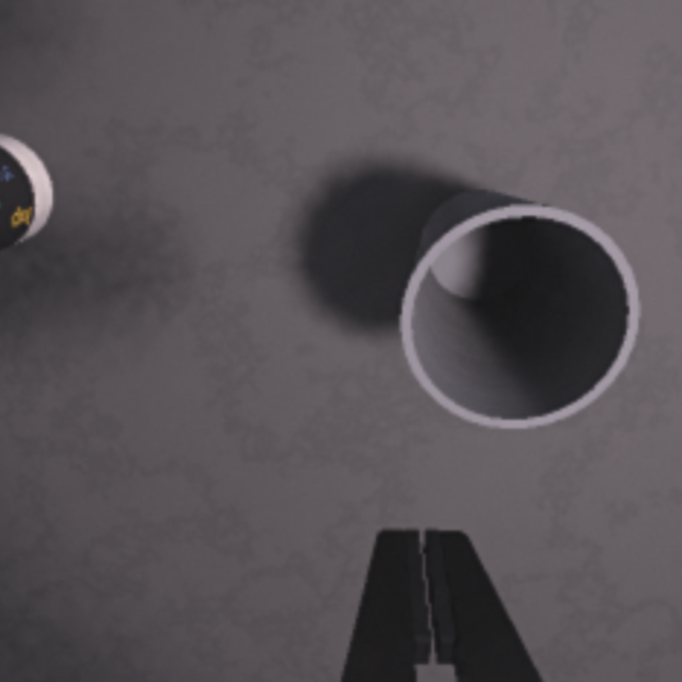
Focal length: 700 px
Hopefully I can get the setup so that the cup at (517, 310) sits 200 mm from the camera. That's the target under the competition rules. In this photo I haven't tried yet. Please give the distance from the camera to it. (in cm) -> 27.1 cm.
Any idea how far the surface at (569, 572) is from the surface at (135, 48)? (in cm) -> 30.4 cm.
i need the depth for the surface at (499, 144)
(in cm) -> 27 cm.
